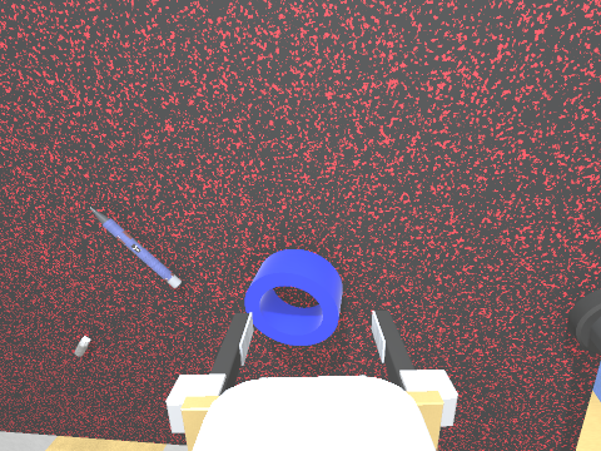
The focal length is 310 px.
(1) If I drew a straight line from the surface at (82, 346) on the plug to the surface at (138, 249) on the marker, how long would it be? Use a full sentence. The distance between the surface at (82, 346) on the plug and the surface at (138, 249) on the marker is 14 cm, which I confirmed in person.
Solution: Taking depth into account, the surface at (82, 346) on the plug and the surface at (138, 249) on the marker are 14 cm apart.
